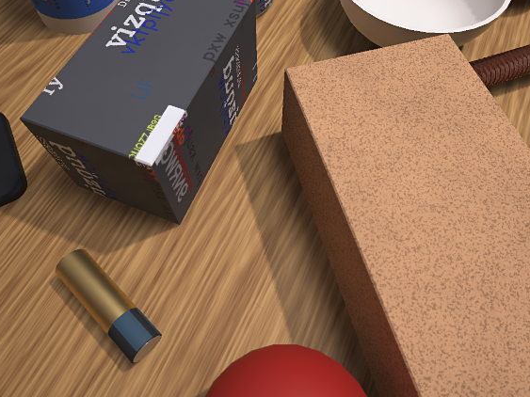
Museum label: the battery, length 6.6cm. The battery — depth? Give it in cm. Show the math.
Real size ~ 6.6 cm, as given
Opposite edges: (67, 255), (149, 352)
Apparent size = sqrt((149 - 67)**2 + (352 - 255)**2) = 127 px
Focal length ~ 410 px
Distance from the camera = focal length * real size / apparent size = 410 * 6.6 / 127 = 21.3 cm
